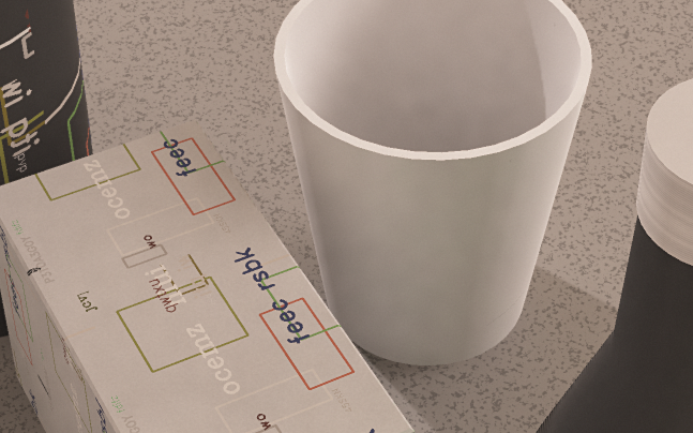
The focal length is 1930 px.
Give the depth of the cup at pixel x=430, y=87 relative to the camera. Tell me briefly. 0.592 metres from the camera.
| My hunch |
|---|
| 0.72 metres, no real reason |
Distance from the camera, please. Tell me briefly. Its depth is about 0.592 metres.
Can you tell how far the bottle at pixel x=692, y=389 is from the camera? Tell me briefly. It's about 0.333 metres away.
